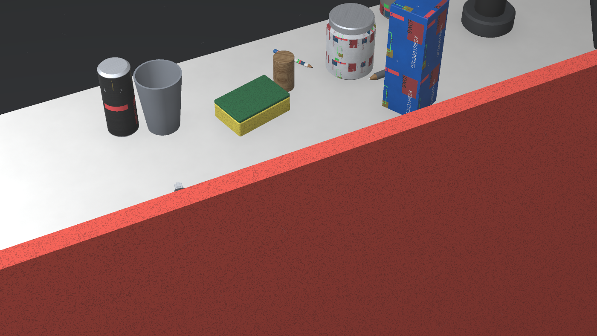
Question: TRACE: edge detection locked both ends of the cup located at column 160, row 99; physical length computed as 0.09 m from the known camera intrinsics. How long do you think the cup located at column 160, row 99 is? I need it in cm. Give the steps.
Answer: True size = 9.0 cm (from the question)
There's nothing to calculate: the length is 9.0 cm.
